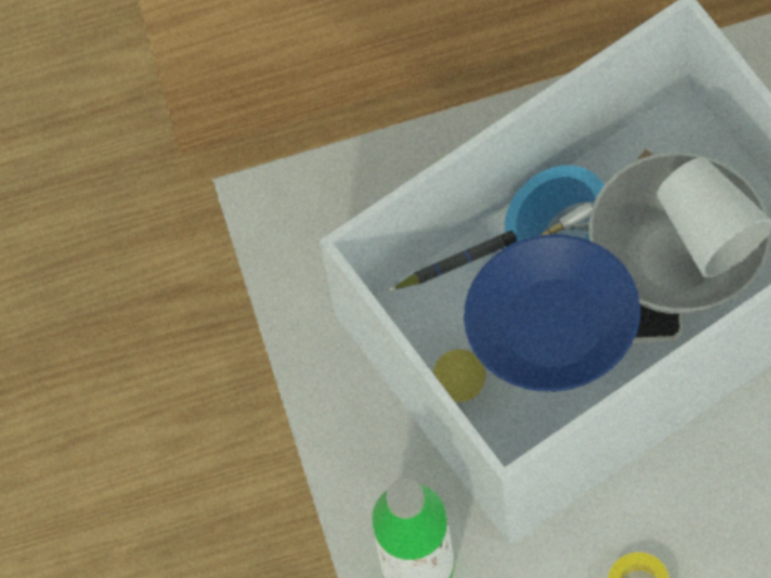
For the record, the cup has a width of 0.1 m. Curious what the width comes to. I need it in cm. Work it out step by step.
True size = 10.0 cm (your figure)
There's nothing to calculate: the width is 10.0 cm.
